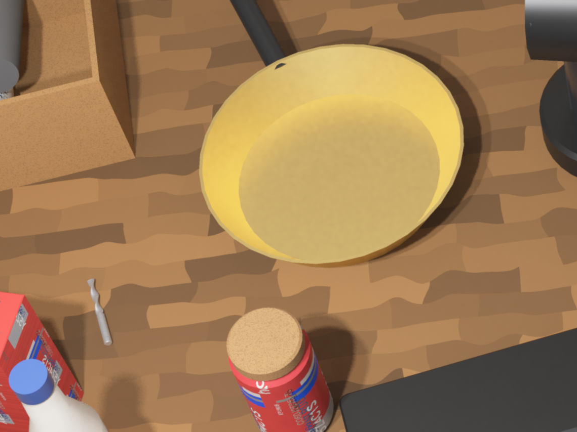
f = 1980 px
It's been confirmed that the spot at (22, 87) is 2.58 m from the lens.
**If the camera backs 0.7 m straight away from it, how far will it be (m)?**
It works out to 3.28 m.

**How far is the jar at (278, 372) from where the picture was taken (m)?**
2.07 m.

